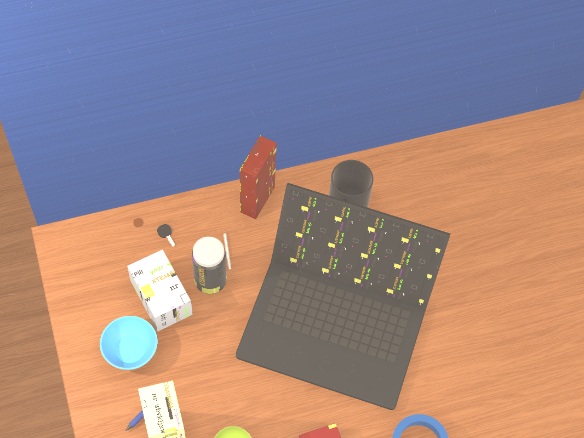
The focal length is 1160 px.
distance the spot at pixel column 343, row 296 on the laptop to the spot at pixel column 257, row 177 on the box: 0.29 metres.
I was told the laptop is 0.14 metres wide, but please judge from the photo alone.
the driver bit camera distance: 2.29 metres.
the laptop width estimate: 0.32 metres.
